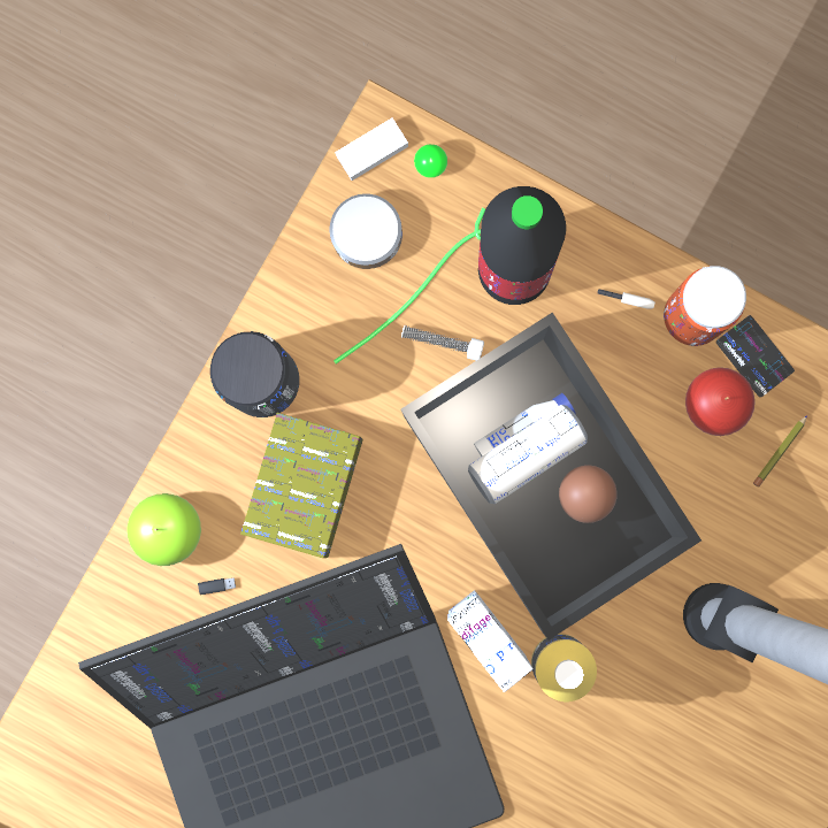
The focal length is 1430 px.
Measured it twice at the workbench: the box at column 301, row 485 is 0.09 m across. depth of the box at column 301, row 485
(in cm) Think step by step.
True size ≈ 9.0 cm (your figure)
Edges: (259, 473), (345, 498)
Size in the image = sqrt((345 - 259)^2 + (498 - 473)^2) = 90 px
Distance = focal length * true size / size in the image = 1430 * 9.0 / 90 = 143.0 cm
